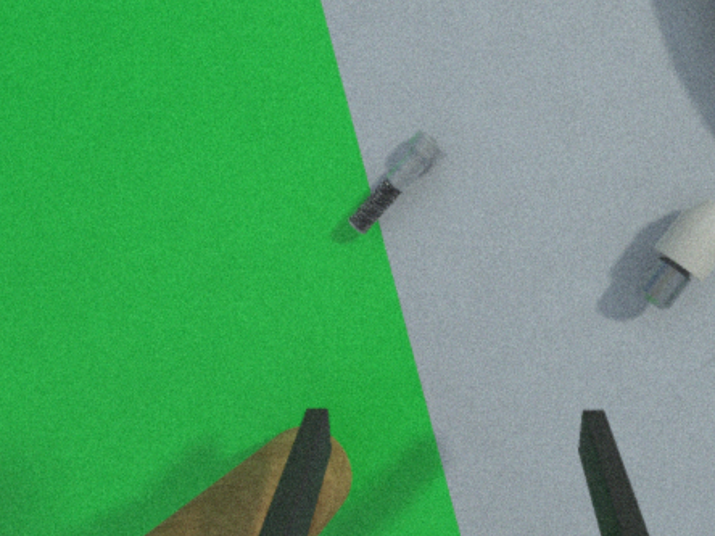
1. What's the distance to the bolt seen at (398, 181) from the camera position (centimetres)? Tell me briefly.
Estimated at 19.4 centimetres.
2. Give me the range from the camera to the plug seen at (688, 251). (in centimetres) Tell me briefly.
15.9 centimetres from the camera.
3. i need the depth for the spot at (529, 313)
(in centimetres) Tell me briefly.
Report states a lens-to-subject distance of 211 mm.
I'll go with the given 21.1 centimetres.
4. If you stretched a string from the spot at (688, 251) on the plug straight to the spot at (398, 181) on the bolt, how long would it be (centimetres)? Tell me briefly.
10 centimetres
